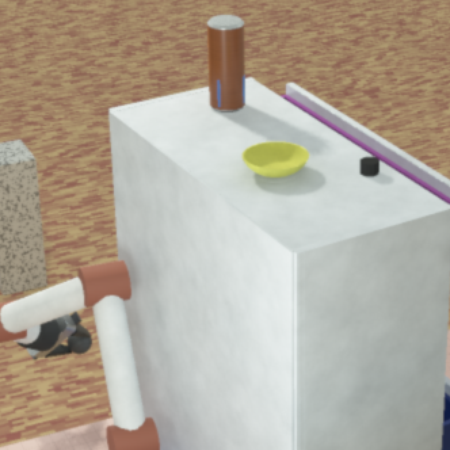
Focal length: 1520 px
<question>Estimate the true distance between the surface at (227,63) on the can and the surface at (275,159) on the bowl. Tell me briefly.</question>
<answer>0.2 m</answer>
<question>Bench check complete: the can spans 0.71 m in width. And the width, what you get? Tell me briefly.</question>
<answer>It looks closer to 0.05 m, so I'd double-check that 0.71 m.</answer>
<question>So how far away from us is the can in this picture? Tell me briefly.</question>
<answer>That's 2.19 m.</answer>
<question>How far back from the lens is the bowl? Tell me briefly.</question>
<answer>Approximately 2.08 m.</answer>
